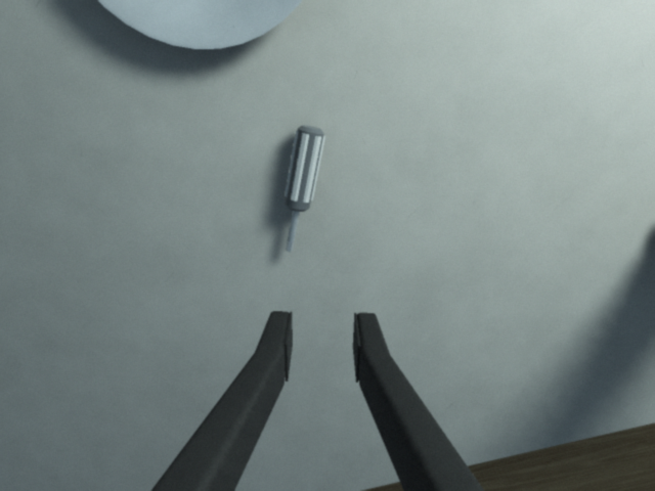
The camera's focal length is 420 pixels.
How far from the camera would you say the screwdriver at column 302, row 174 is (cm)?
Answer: 35 centimetres
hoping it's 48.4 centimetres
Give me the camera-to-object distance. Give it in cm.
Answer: 35 centimetres
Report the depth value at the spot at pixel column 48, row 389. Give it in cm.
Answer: 44.8 centimetres
